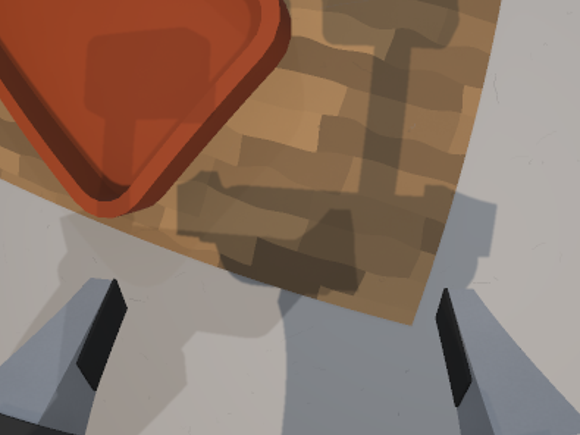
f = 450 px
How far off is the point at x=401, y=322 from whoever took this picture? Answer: 197 millimeters
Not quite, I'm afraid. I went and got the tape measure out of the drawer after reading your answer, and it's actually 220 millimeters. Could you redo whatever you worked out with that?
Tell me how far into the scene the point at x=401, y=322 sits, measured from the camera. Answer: 220 millimeters
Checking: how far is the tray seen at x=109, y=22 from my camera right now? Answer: 222 millimeters
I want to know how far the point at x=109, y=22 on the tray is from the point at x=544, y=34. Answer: 235 millimeters
